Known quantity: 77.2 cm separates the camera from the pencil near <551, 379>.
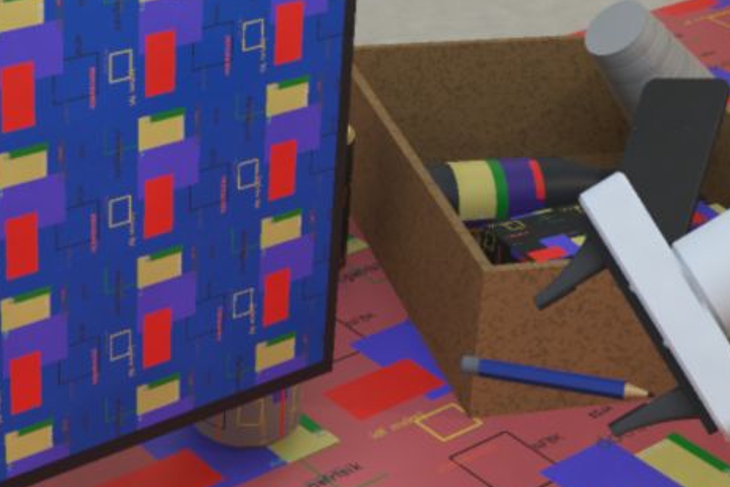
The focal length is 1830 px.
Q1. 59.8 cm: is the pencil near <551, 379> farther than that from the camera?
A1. yes

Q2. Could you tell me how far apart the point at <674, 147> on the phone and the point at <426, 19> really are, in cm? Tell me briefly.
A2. 232.4 cm

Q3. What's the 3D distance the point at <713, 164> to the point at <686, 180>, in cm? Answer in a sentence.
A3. I get 13.9 cm.

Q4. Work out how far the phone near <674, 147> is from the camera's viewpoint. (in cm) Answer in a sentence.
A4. It's 110 cm away.

